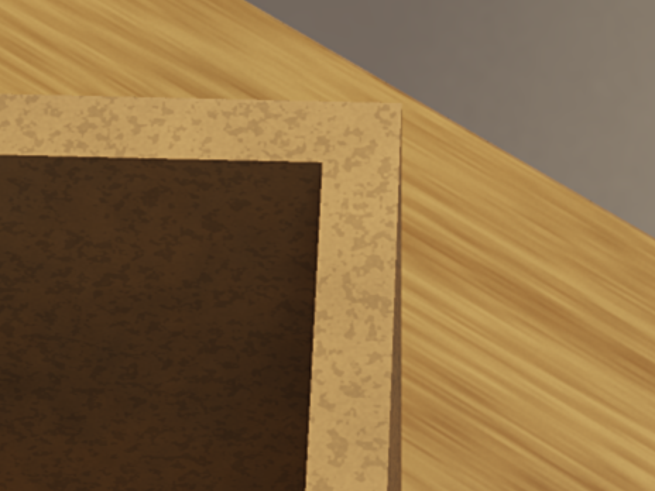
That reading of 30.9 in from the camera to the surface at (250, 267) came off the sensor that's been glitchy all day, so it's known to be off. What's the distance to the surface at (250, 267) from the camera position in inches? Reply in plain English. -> Around 25.4 in.
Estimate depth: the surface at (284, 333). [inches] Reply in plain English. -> It's about 26 in away.
